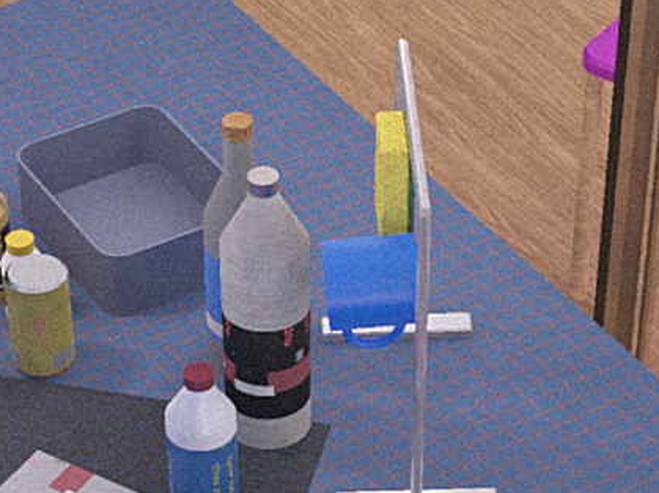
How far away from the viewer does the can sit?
2.63 metres
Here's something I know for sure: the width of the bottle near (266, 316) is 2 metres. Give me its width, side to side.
I think there's been a mix-up: it looks like 0.08 metres, not 2 metres.
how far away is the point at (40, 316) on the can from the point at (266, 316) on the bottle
0.28 metres
